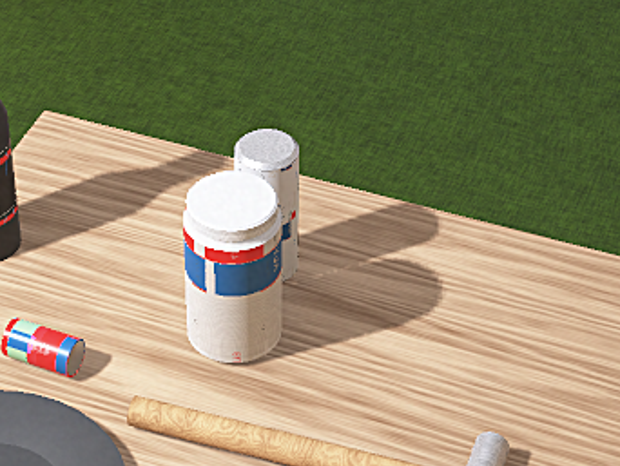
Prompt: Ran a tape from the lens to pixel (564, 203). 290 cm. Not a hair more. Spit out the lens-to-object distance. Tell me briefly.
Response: The range from the camera to pixel (564, 203) is 290 cm.

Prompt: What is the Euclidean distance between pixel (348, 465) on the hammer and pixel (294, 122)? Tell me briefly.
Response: Taking depth into account, pixel (348, 465) on the hammer and pixel (294, 122) are 150 cm apart.

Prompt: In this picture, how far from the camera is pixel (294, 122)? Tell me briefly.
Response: Relative to the camera, pixel (294, 122) sits at a depth of 303 cm.

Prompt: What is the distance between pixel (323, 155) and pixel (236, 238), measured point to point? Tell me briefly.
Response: The distance from pixel (323, 155) to pixel (236, 238) is 139 cm.

